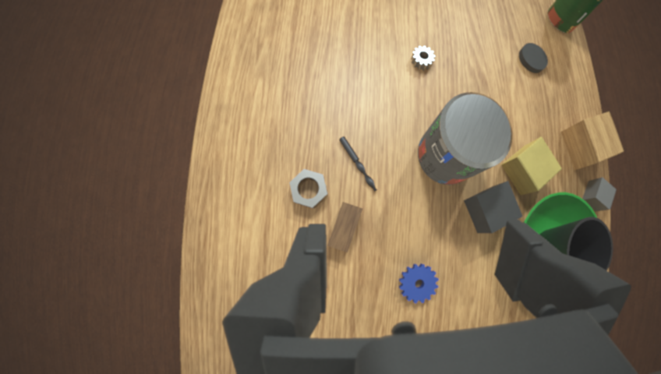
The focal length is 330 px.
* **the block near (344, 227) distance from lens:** 36 cm
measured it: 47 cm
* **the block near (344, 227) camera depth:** 47 cm
